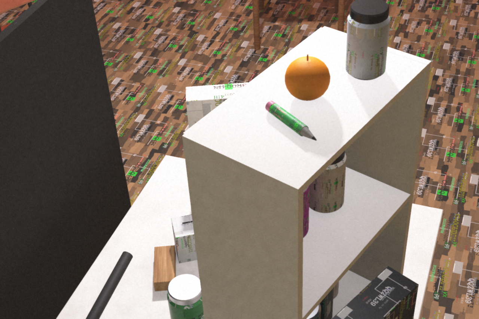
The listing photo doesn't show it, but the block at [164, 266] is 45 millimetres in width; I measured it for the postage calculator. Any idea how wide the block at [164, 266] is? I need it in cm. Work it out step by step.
Actual span = 4.5 cm, as given
So the width is 4.5 cm.
